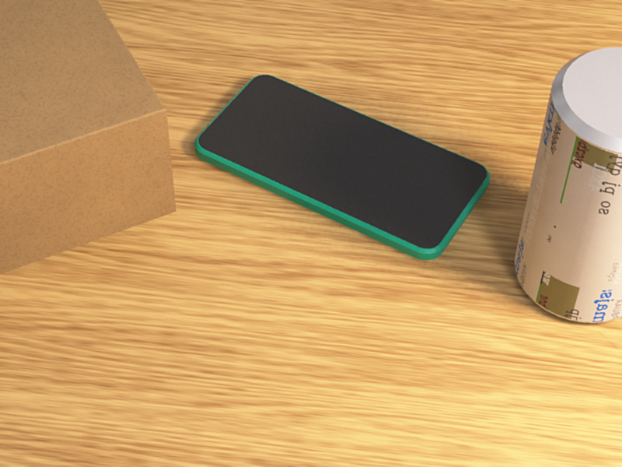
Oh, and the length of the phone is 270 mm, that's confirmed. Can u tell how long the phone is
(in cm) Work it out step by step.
True span ≈ 27.0 cm (your figure)
There's nothing to calculate: the length is 27.0 cm.
